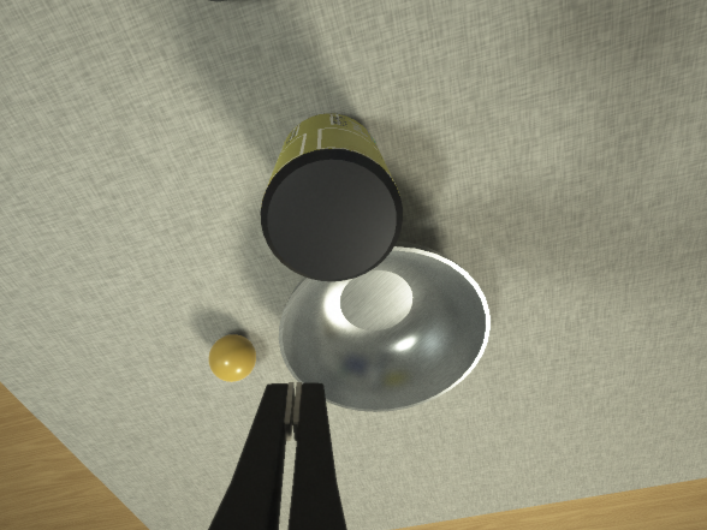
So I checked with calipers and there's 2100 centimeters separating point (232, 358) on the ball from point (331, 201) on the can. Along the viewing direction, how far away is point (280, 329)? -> ~30.2 centimeters
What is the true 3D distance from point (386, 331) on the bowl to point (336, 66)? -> ~22.5 centimeters
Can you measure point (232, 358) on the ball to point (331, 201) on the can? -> It looks closer to 20.3 centimeters, so I'd double-check that 2100 centimeters.
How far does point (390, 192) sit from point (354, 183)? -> ~1.9 centimeters
